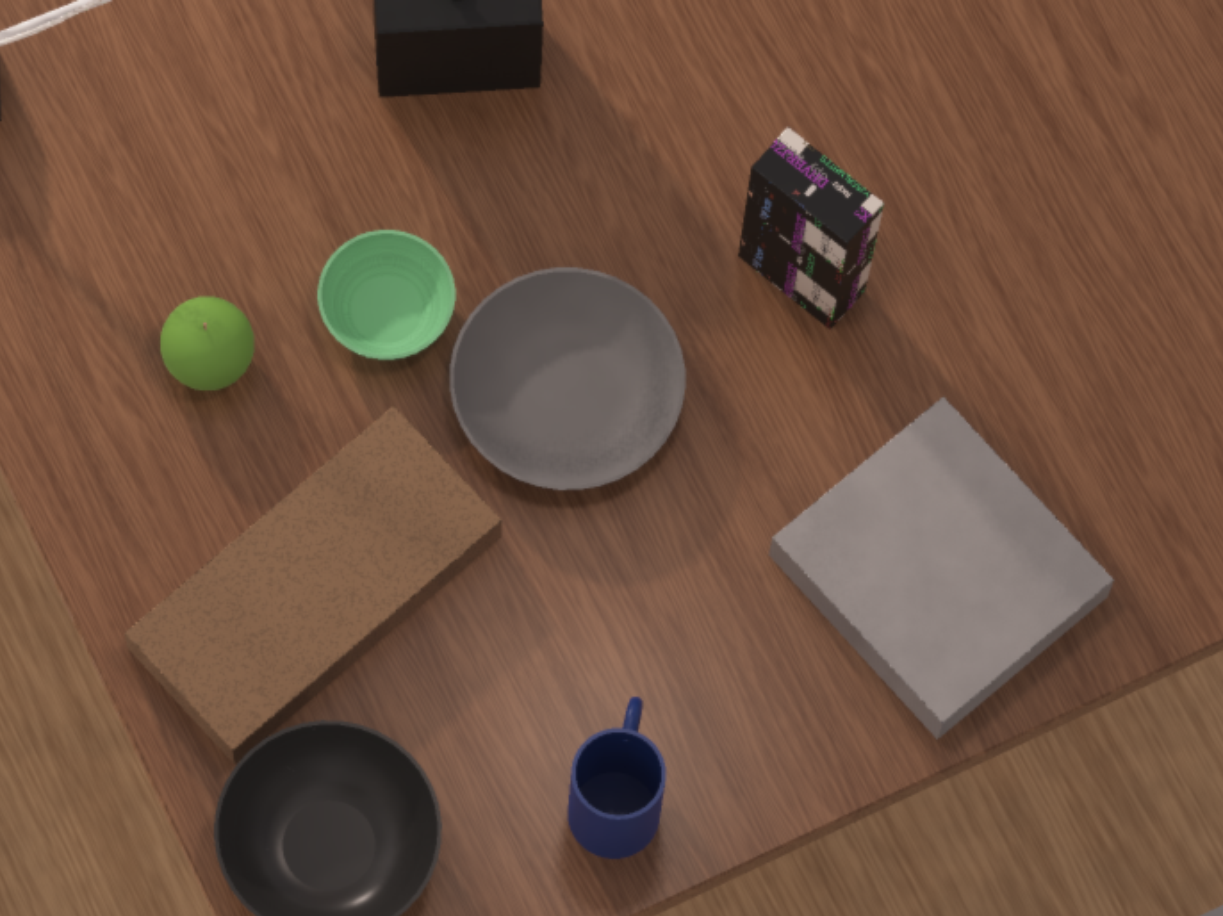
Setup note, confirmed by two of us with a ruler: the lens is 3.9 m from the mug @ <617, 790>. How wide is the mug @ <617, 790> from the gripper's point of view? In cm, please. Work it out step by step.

Distance from the camera ≈ 390.0 cm (as stated)
Edge pixels: (571, 773), (663, 781)
Apparent size = √((663 − 571)² + (781 − 773)²) = 92 px
Focal length ≈ 5440 px
Real size = distance from the camera × apparent size ÷ focal length = 390.0 × 92 ÷ 5440 = 6.6 cm
